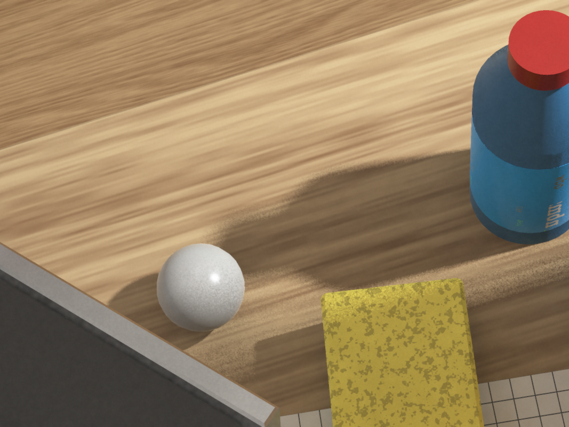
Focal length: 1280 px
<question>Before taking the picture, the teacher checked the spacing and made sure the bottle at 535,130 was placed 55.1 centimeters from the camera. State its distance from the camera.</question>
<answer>55.1 centimeters</answer>
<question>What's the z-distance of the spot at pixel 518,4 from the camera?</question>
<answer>71 centimeters</answer>
